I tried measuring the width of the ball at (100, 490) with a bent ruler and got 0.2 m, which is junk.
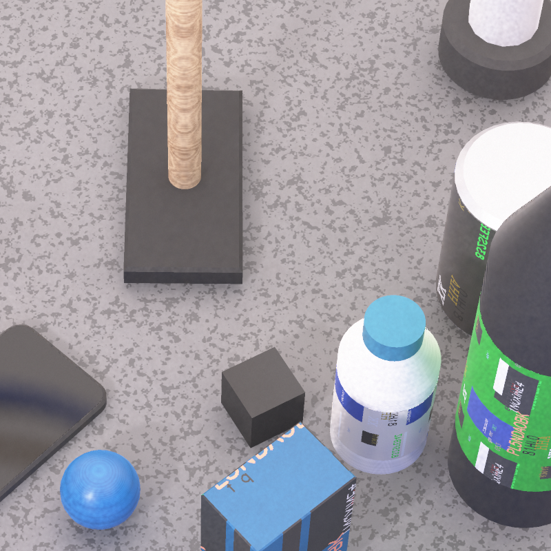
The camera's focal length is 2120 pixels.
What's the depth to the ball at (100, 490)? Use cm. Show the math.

True size ~ 3.9 cm
Edges: (60, 489), (140, 489)
Size in pixels = 140 - 60 = 80 px
Distance = focal length * true size / size in pixels = 2120 * 3.9 / 80 = 103.3 cm
